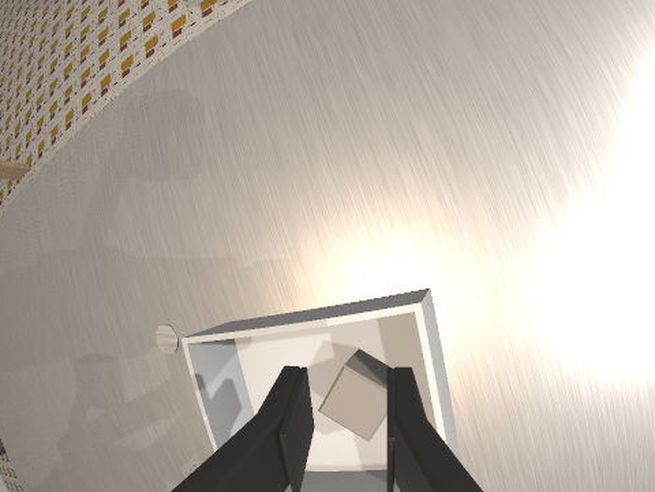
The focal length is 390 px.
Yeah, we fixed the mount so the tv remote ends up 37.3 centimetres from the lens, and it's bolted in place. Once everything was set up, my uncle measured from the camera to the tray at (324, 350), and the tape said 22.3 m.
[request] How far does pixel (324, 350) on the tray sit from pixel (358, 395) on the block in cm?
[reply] 4.5 centimetres
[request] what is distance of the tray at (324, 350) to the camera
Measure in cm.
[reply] About 22.3 centimetres, going by the photo. Is 22.3 m a typo?
